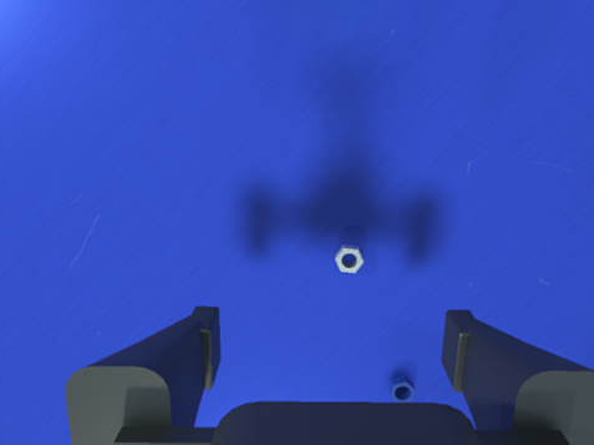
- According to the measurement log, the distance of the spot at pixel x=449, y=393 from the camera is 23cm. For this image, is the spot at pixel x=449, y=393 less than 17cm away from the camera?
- nope
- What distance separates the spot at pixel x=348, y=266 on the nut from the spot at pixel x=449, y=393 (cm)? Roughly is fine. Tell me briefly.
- Straight line: 8cm.
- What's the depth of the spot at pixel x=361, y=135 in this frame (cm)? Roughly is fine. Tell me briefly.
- The camera is 20cm from the spot at pixel x=361, y=135.
